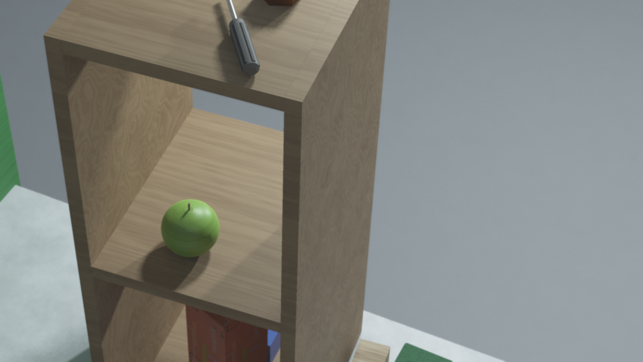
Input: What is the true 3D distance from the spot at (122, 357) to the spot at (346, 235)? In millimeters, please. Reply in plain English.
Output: My estimate is 326 millimeters.
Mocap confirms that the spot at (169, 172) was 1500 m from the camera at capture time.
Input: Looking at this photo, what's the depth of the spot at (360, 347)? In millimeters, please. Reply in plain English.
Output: Close to 1740 millimeters.
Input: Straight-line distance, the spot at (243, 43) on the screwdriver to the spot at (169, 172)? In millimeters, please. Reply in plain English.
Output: My estimate is 384 millimeters.
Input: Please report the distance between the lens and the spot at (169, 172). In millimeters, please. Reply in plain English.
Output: About 1546 millimeters, going by the photo. Is 1500 m a typo?
